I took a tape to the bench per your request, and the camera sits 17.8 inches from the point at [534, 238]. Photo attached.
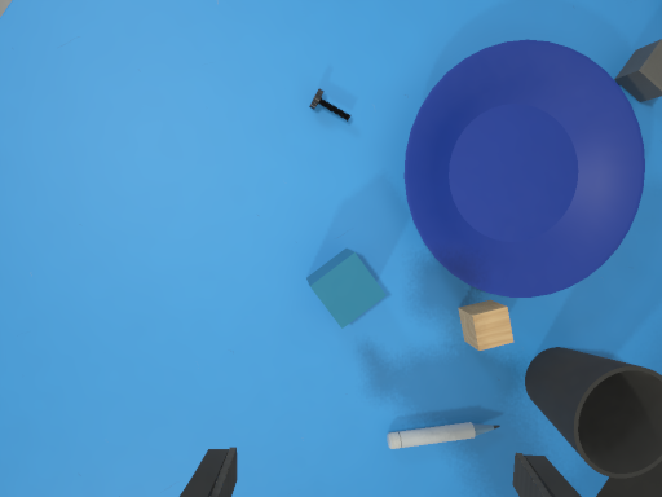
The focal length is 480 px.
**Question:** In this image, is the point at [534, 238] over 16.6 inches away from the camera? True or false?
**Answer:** True

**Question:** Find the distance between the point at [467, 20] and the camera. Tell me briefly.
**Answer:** It's 17 inches away.

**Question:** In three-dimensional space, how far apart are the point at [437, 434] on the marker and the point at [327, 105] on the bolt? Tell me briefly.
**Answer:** It comes to 12.4 inches.

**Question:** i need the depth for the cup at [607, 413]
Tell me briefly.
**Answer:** The depth is 17.3 inches.

